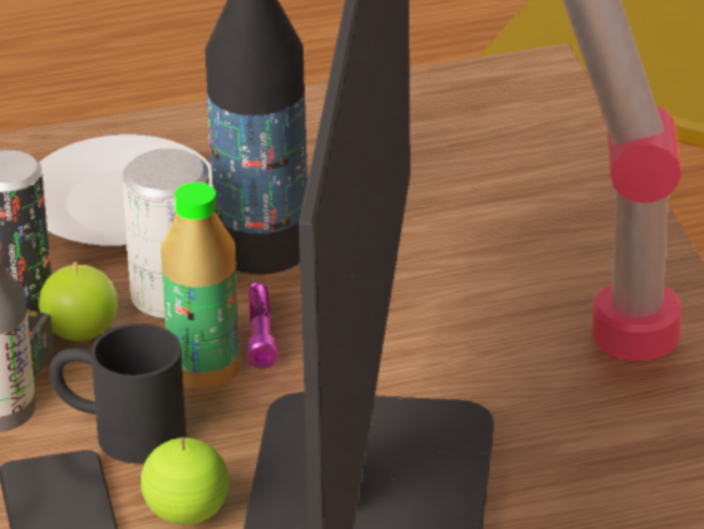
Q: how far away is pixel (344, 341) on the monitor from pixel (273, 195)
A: 0.49 m.
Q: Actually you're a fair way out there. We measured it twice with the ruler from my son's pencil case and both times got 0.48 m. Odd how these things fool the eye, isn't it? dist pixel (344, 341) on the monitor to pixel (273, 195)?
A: 0.48 m.
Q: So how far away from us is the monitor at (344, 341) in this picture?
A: 2.04 m.
